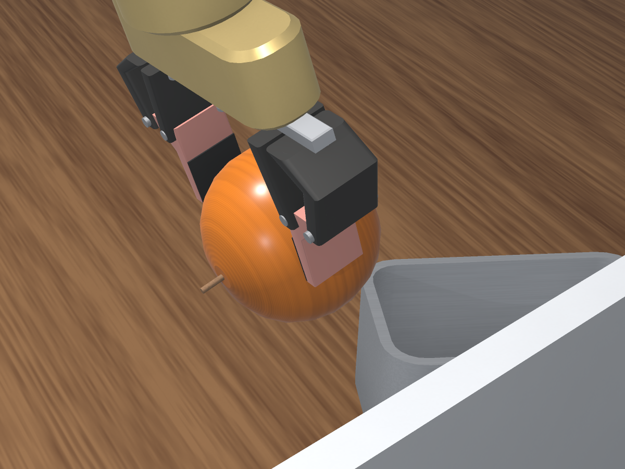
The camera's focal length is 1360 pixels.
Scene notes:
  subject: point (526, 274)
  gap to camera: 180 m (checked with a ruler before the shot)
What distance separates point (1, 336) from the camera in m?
0.741 m
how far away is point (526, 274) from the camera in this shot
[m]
It looks closer to 0.715 m, so I'd double-check that 180 m.
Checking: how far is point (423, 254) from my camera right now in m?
0.834 m
